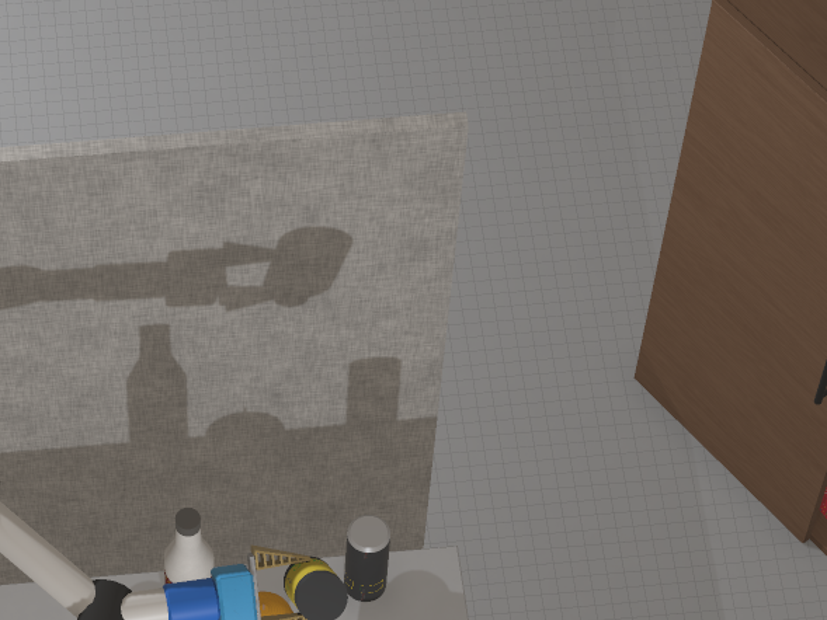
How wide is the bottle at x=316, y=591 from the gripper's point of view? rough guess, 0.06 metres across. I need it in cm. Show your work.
Distance ≈ 354.0 cm
Endpoints: (295, 605), (336, 574)
Size in pixels = √((336 − 295)² + (605 − 574)²) = 51 px
Focal length ≈ 3170 px
Physical size = distance × size in pixels ÷ focal length = 354.0 × 51 ÷ 3170 = 5.7 cm
